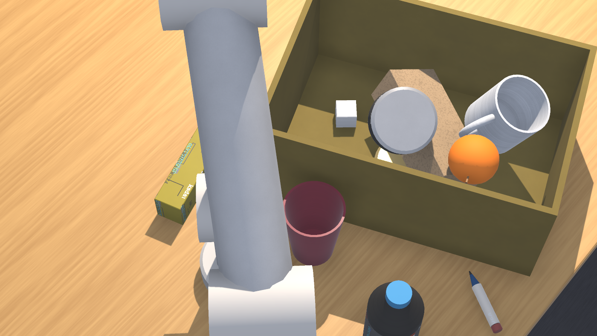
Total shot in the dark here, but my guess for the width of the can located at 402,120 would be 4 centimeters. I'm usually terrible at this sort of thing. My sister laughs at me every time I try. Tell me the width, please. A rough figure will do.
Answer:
Close to 9 centimeters.
